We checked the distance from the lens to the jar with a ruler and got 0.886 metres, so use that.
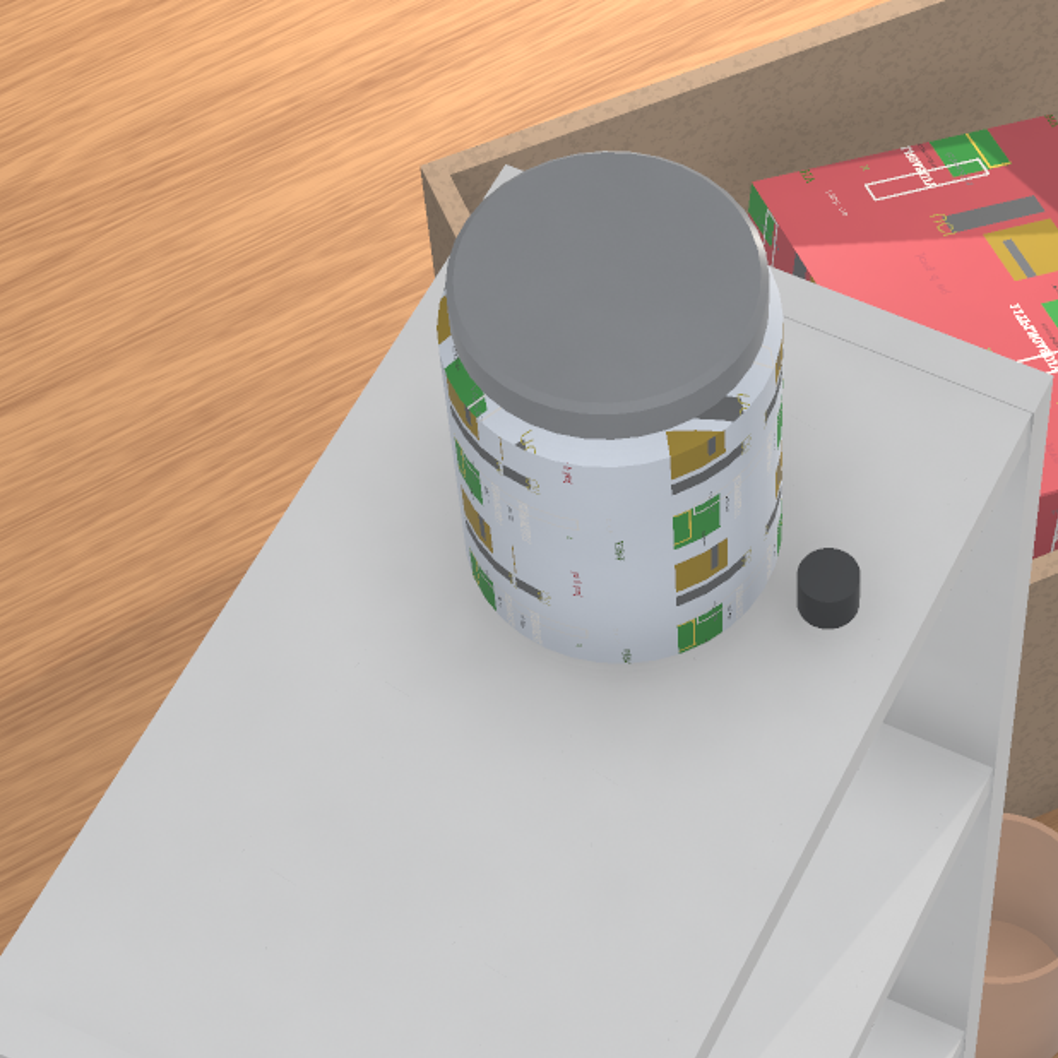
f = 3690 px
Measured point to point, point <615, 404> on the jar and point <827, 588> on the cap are 0.12 metres apart.
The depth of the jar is 0.886 metres.
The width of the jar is 0.084 metres.
